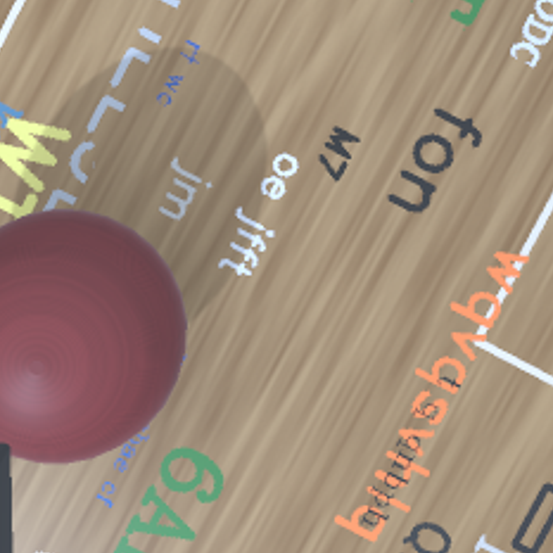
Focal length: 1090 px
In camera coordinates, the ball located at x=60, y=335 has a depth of 21cm.
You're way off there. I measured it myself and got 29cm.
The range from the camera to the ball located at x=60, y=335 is 29cm.
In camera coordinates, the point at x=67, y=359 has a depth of 29cm.
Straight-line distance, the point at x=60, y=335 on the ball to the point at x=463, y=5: 16cm.
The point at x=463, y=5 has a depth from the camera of 34cm.
